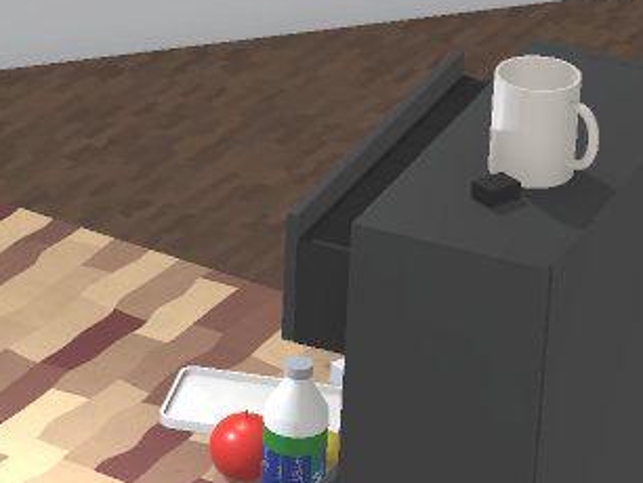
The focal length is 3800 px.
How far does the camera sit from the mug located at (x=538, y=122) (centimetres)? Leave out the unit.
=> 363
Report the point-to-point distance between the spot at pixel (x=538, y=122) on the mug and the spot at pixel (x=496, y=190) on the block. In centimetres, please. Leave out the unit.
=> 8
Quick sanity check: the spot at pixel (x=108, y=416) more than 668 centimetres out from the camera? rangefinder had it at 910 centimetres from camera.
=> yes
